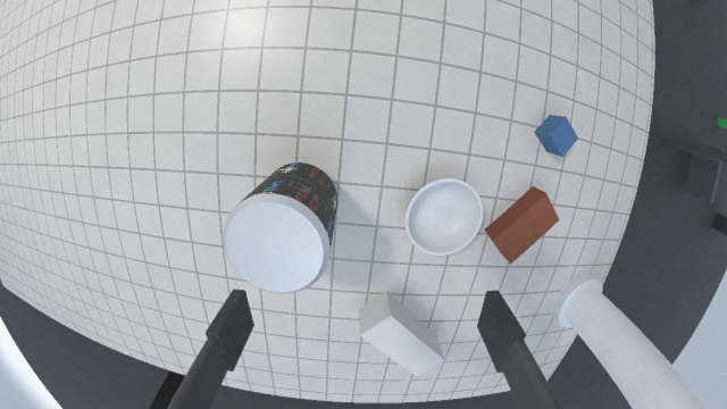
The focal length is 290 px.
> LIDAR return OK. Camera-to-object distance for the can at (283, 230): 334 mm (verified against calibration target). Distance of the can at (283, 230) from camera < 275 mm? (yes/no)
No.
